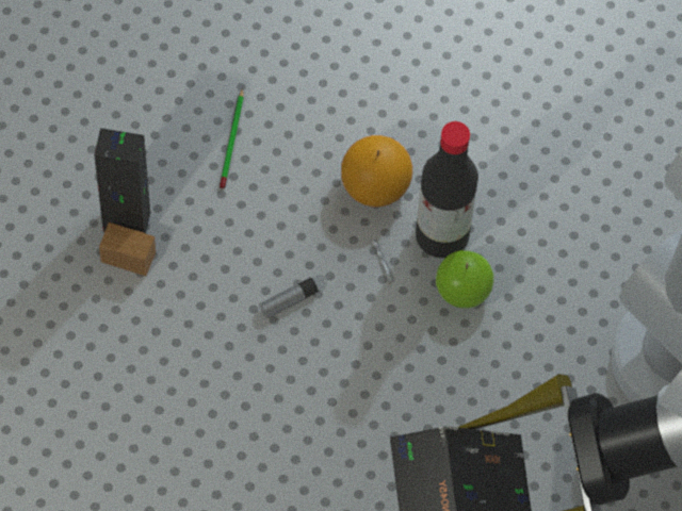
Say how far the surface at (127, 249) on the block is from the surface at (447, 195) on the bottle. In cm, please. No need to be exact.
36cm
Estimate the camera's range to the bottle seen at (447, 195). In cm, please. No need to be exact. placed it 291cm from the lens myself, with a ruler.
291cm
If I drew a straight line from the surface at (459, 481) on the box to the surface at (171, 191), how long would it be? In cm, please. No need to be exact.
59cm
